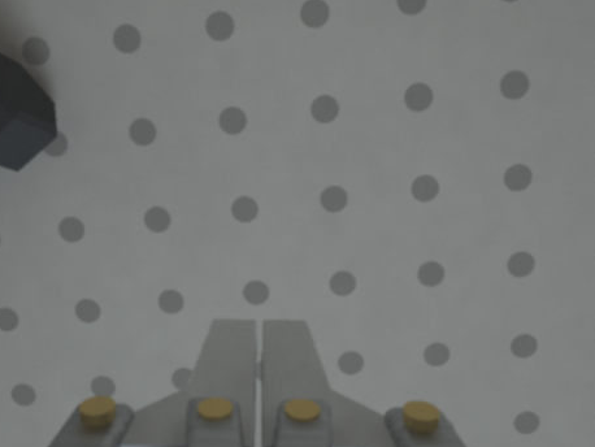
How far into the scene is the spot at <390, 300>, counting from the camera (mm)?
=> 211mm
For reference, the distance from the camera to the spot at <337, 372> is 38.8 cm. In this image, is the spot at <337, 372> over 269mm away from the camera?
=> Yep
